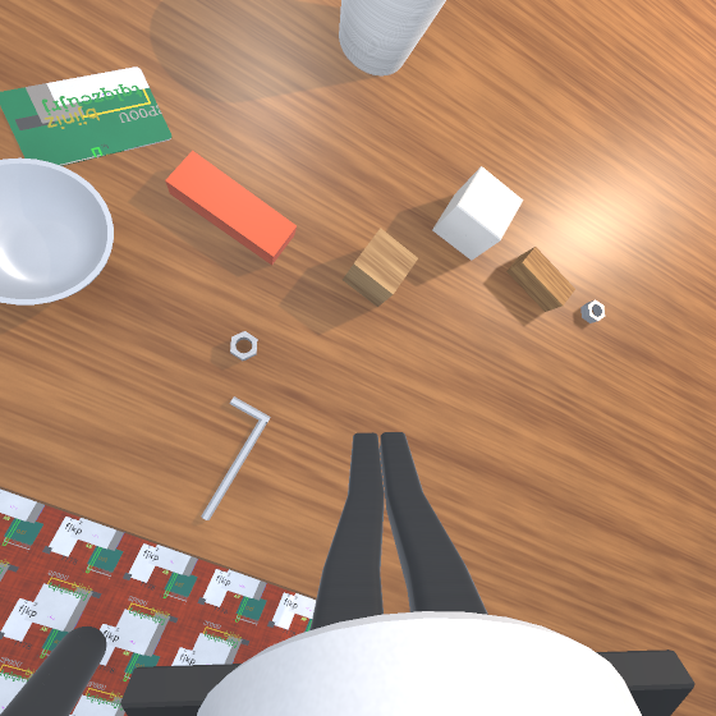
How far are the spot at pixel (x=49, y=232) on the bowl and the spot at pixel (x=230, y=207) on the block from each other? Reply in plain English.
The distance from the spot at pixel (x=49, y=232) on the bowl to the spot at pixel (x=230, y=207) on the block is 0.106 meters.
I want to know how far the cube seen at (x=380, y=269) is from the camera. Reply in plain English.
Relative to the camera, the cube seen at (x=380, y=269) sits at a depth of 0.262 meters.
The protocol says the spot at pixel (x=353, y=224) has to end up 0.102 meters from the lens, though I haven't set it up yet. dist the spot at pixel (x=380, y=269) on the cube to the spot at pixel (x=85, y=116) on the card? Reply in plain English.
Taking depth into account, the spot at pixel (x=380, y=269) on the cube and the spot at pixel (x=85, y=116) on the card are 0.212 meters apart.
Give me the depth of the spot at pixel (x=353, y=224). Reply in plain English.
The camera sees the spot at pixel (x=353, y=224) at a depth of 0.297 meters.
